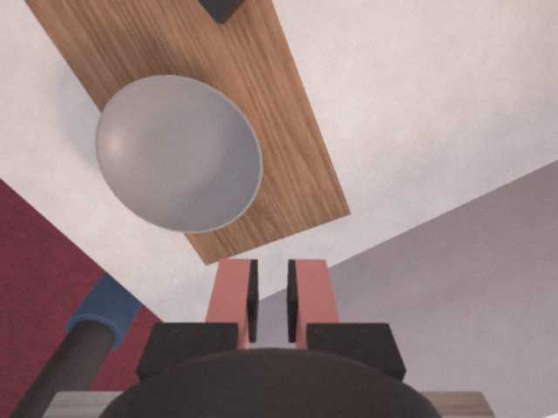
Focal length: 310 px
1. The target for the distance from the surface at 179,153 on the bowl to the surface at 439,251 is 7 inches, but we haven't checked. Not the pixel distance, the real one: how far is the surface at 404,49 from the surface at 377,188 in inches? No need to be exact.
About 6 inches.
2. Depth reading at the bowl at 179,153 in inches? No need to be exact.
About 15 inches.
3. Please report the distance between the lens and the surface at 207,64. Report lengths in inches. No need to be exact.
About 13 inches.
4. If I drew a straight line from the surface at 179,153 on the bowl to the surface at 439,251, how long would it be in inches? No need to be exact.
About 19 inches.
